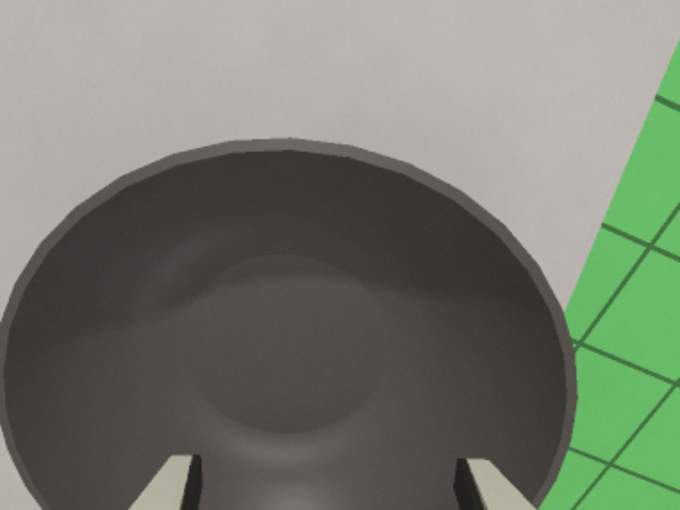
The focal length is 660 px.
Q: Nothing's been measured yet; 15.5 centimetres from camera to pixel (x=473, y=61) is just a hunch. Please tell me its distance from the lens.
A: 20.4 centimetres
